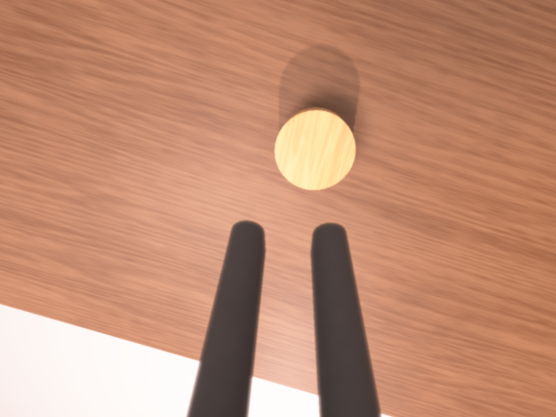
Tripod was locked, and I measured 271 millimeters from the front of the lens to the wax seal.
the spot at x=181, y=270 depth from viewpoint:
283 millimeters
